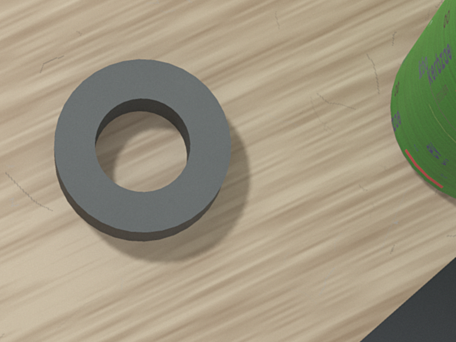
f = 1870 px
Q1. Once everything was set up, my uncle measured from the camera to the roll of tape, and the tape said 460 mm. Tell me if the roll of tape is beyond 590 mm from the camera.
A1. no

